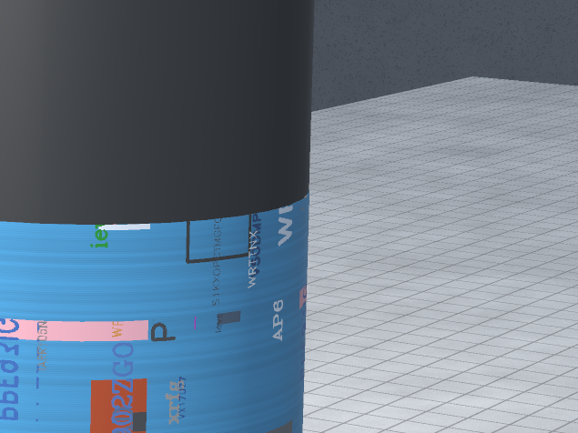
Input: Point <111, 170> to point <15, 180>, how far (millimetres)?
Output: 14 millimeters
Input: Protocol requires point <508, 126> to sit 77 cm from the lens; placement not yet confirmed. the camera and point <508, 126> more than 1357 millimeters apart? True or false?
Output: true
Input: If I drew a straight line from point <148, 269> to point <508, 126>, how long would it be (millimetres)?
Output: 1218 millimeters
